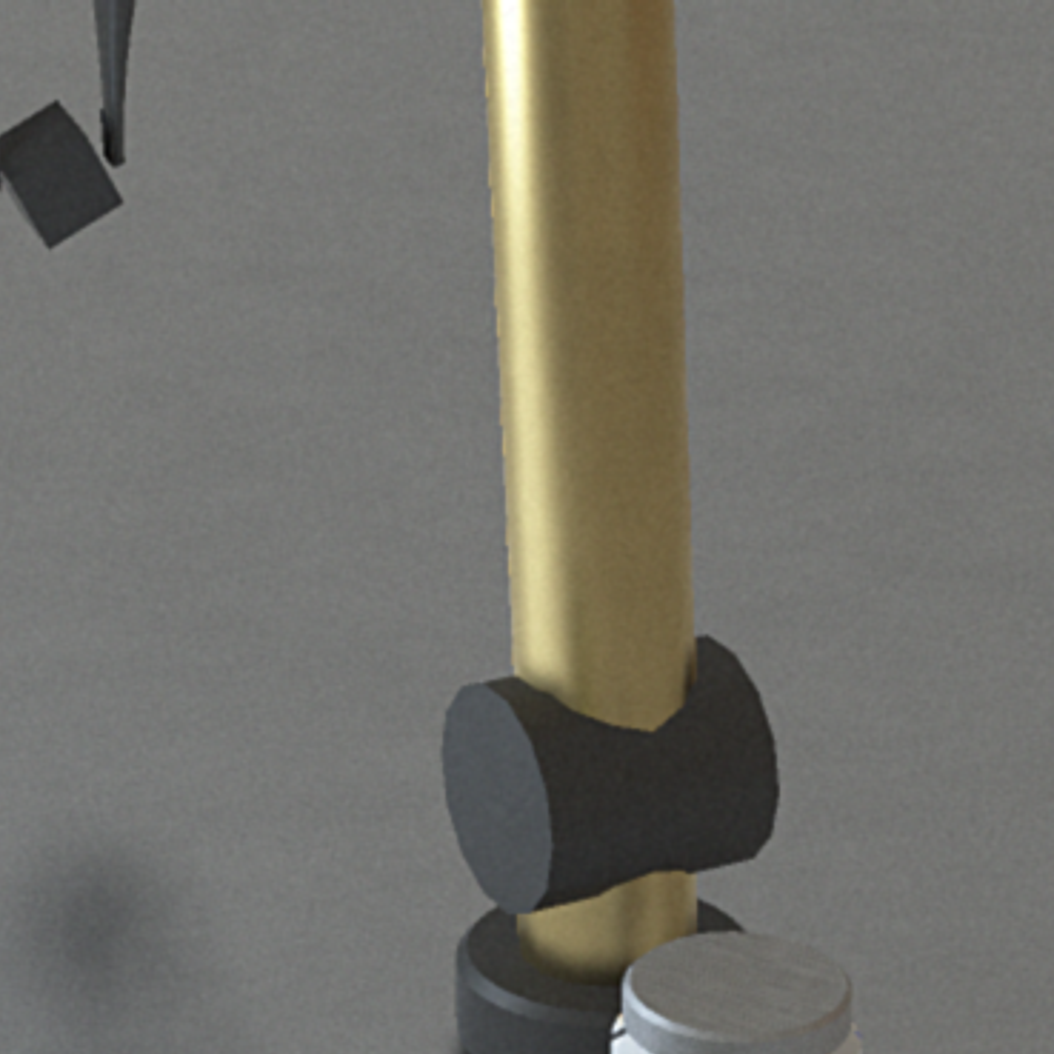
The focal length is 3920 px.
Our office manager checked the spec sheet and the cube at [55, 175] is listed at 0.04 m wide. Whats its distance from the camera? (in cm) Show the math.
Real span ≈ 4.0 cm, as given
Endpoints: (14, 198), (92, 150)
Apparent span = √((92 − 14)² + (198 − 150)²) = 92 px
Distance = focal length × real span ÷ apparent span = 3920 × 4.0 ÷ 92 = 170.4 cm
